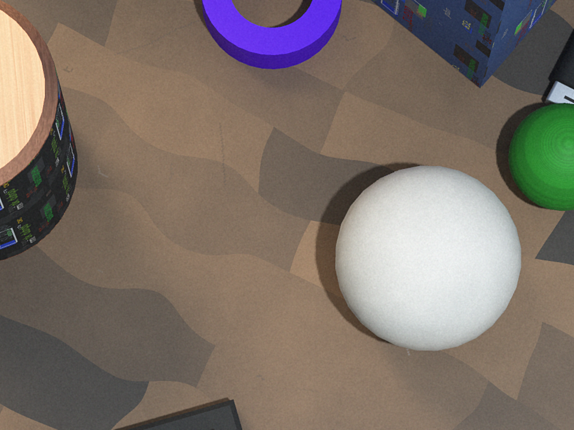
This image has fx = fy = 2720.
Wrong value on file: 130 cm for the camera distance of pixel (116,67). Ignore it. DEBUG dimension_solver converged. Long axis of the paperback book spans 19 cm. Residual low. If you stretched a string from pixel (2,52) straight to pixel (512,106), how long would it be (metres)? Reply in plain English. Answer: I get 0.213 m.
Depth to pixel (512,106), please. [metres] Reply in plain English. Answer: Pixel (512,106) sits about 1.025 m away.
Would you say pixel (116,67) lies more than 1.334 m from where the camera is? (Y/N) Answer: N
